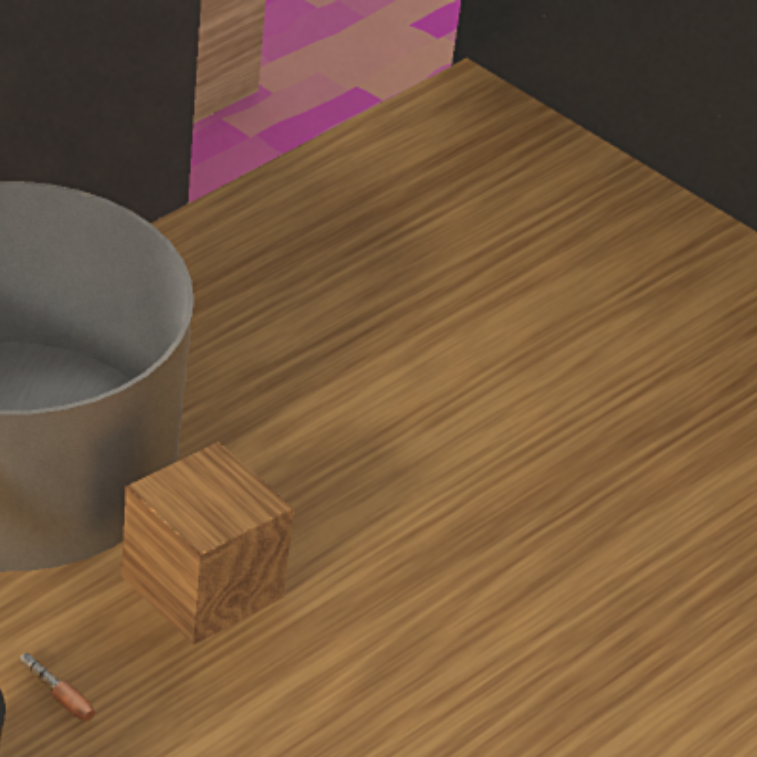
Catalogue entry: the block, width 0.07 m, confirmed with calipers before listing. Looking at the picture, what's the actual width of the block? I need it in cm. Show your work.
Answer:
Physical size = 7.0 cm, as given
Answer: 7.0 cm
